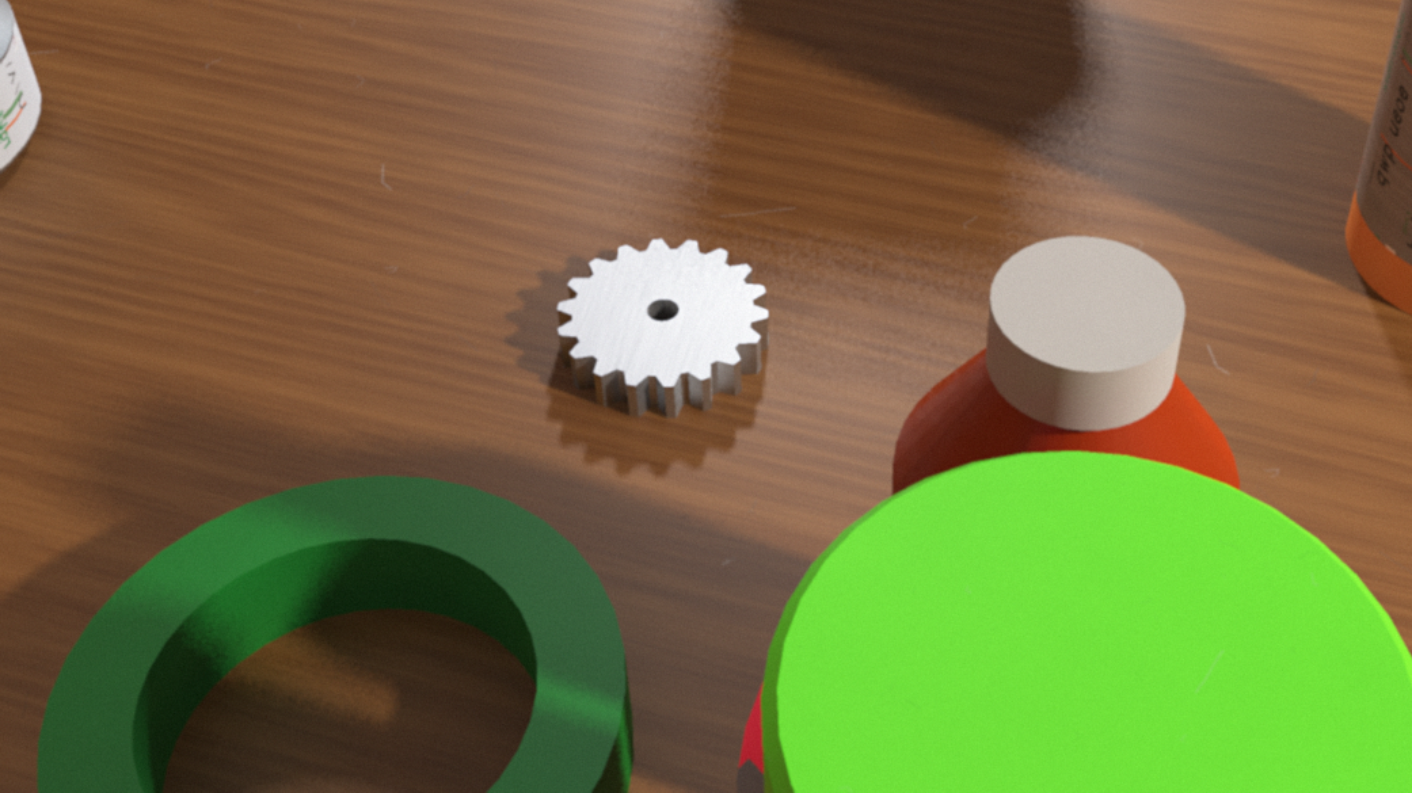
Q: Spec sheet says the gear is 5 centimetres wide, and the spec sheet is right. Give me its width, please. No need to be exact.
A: 5 centimetres
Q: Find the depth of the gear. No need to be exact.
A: 46 centimetres
